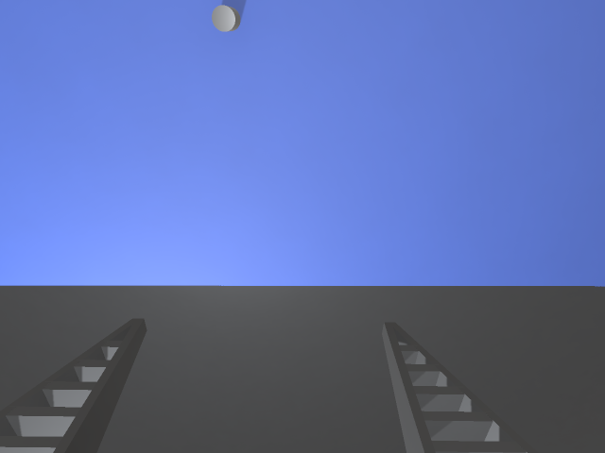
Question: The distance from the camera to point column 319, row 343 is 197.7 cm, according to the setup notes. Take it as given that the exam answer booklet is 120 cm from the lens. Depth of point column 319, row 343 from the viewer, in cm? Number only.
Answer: 197.7

